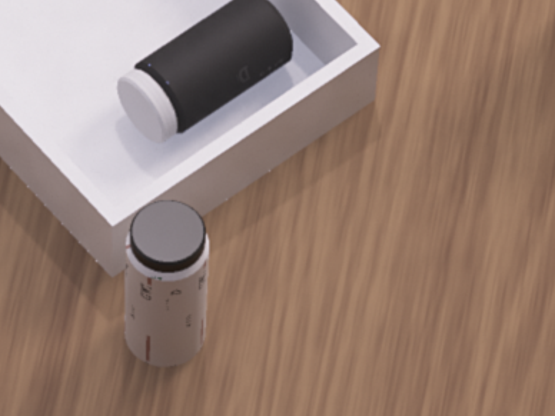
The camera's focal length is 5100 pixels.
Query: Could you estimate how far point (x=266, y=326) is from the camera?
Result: ~384 centimetres
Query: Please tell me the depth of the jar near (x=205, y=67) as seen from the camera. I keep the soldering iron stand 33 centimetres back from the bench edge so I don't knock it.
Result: ~388 centimetres
